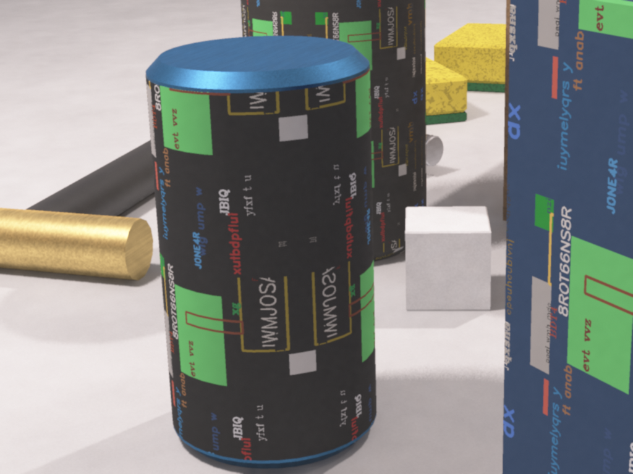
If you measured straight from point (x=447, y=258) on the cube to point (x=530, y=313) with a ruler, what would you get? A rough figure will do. 27 cm
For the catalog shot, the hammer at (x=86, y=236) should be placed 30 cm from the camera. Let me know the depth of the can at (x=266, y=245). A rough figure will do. 35 cm
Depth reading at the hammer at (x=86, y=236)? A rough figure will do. 53 cm
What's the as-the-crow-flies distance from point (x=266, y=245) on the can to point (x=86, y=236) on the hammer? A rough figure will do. 20 cm
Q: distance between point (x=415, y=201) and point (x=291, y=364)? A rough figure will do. 20 cm
